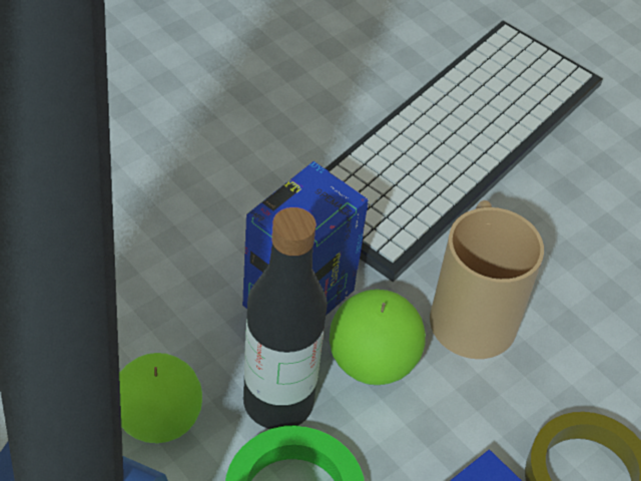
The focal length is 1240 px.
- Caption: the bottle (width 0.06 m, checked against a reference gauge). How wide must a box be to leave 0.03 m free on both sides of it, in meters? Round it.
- 0.12 m
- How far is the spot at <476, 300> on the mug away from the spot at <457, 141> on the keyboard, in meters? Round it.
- around 0.26 m
